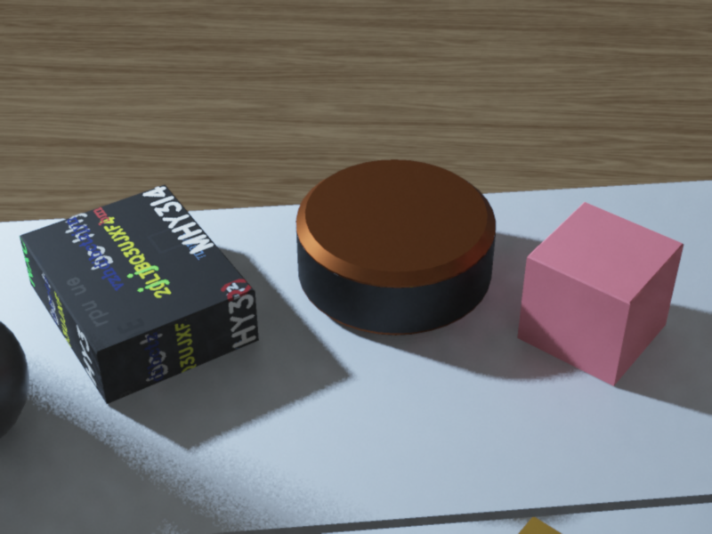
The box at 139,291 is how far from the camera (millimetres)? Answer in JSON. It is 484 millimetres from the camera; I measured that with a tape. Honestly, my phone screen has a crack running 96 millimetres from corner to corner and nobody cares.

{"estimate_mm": 484}

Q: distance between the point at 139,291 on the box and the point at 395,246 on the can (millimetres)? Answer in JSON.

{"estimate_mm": 106}

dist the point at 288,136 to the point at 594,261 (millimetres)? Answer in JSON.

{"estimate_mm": 2273}

